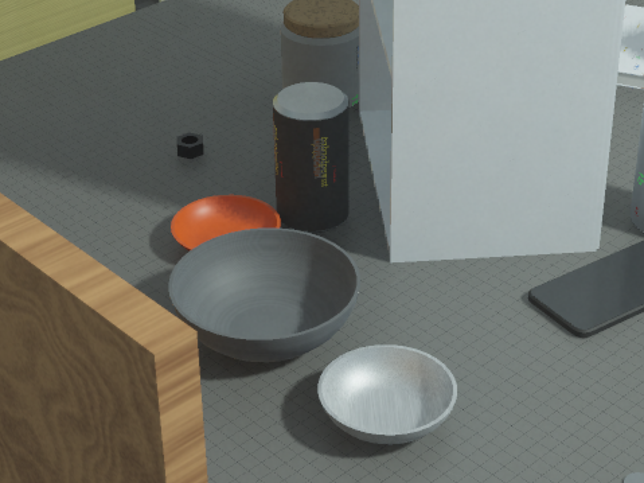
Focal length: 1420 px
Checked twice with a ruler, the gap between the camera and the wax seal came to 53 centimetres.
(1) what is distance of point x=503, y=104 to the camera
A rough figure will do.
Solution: approximately 115 centimetres
